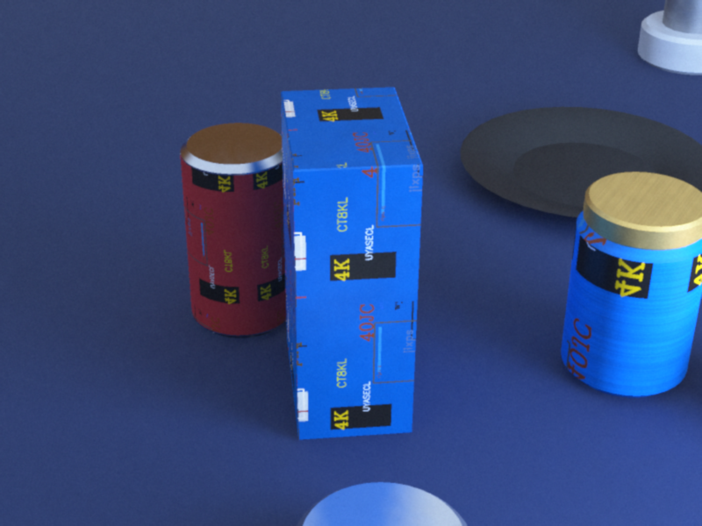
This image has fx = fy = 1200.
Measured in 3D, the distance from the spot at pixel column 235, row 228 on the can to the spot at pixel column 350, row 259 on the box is 0.12 m.
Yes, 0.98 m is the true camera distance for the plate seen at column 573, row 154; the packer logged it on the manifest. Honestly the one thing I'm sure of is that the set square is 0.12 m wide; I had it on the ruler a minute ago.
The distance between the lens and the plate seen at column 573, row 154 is 0.98 m.
